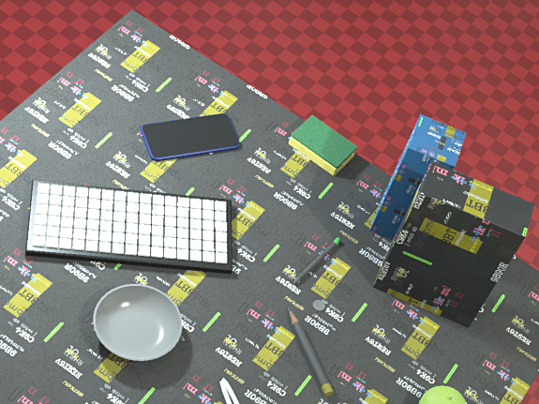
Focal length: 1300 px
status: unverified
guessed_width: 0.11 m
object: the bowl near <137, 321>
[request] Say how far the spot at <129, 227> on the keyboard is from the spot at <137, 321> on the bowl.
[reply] roughly 0.15 m
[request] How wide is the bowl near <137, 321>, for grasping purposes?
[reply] roughly 0.12 m
